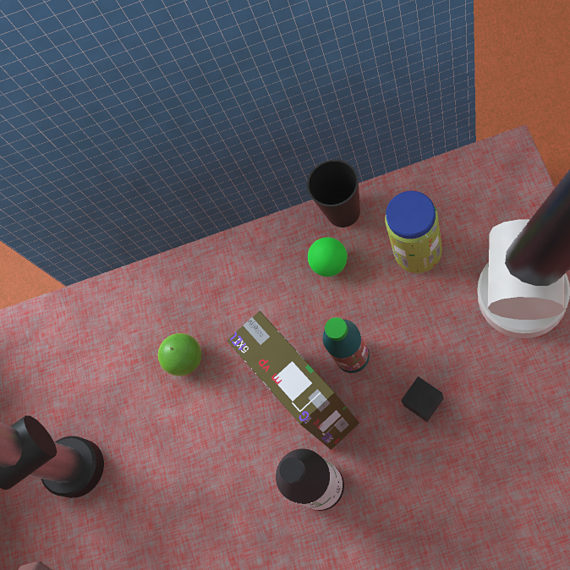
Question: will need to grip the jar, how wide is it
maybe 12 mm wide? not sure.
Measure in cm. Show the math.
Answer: Depth ≈ 116.6 cm
Edges: (390, 237), (438, 225)
Size in pixels = √((438 − 390)² + (237 − 225)²) = 49 px
Focal length ≈ 810 px
Actual size = depth × size in pixels ÷ focal length = 116.6 × 49 ÷ 810 = 7.1 cm
